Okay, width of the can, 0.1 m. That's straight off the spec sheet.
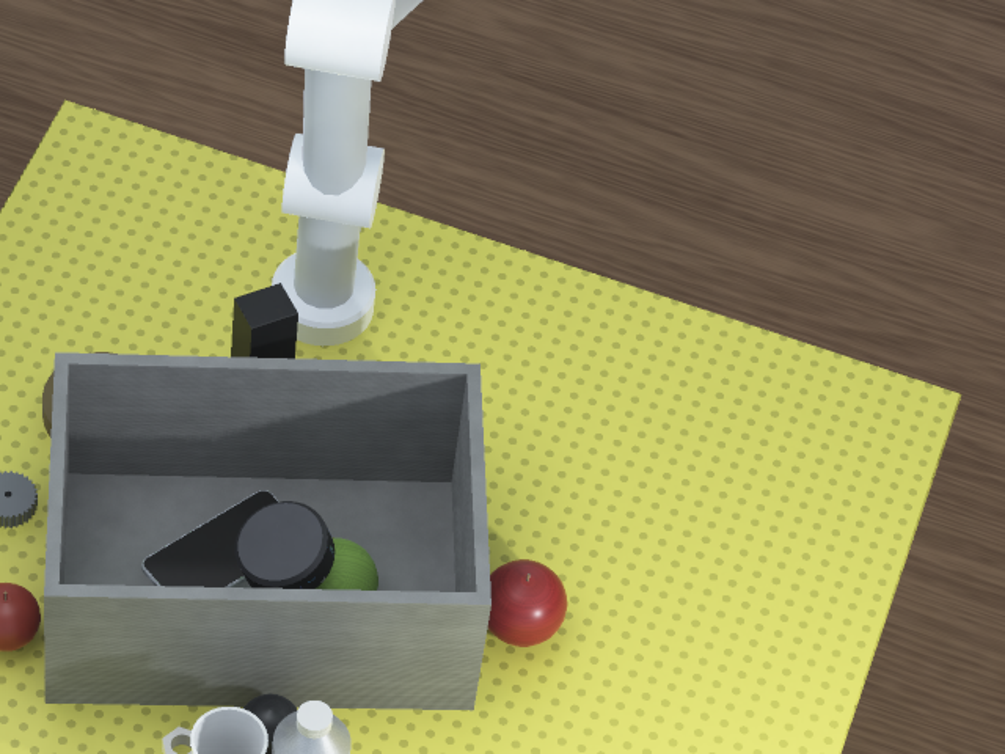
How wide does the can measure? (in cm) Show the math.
Real span ≈ 10.0 cm (your figure)
There's nothing to calculate: the width is 10.0 cm.
